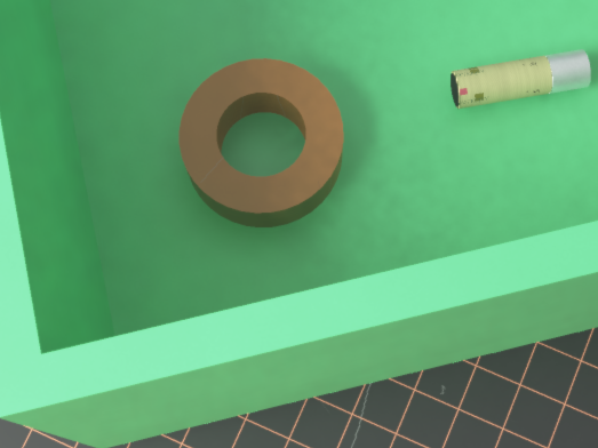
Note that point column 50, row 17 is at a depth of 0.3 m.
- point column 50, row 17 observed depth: 0.3 m
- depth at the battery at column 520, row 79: 0.286 m
